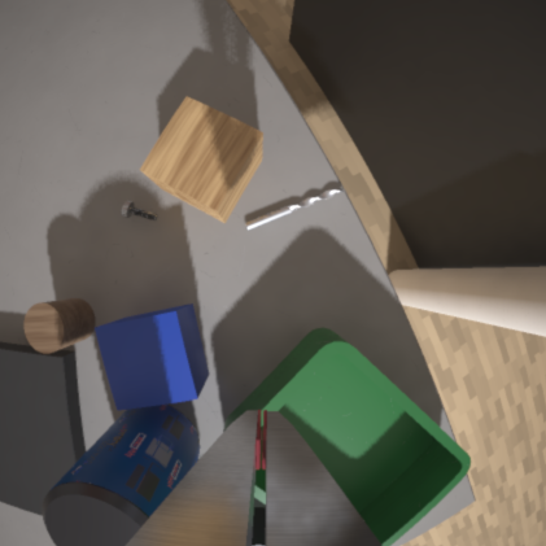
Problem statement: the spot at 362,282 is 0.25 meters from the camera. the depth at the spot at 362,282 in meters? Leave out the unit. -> 0.25
